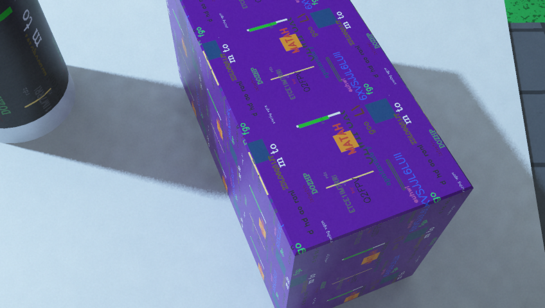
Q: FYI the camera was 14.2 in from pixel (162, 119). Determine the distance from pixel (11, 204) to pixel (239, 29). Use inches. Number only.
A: 6.8
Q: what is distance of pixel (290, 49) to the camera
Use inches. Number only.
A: 10.1
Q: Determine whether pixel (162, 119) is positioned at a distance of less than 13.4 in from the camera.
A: no
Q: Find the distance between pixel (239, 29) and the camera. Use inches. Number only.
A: 10.3
